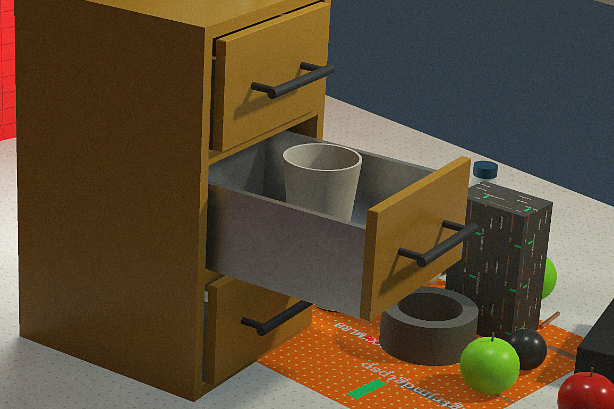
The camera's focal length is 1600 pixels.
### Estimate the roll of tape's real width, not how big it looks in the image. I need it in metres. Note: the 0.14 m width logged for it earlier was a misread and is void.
0.11 m

